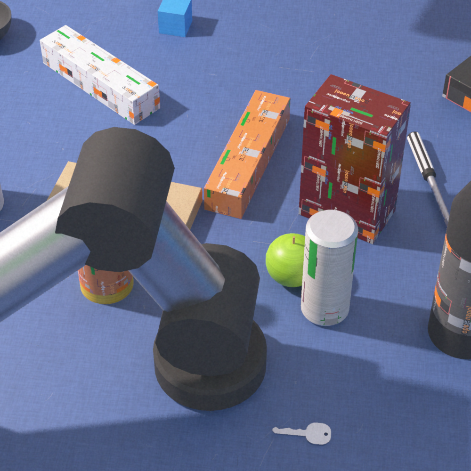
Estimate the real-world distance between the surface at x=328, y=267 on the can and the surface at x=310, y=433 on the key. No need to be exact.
17 cm
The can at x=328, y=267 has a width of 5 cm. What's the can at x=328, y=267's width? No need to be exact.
5 cm
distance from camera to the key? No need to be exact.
111 cm
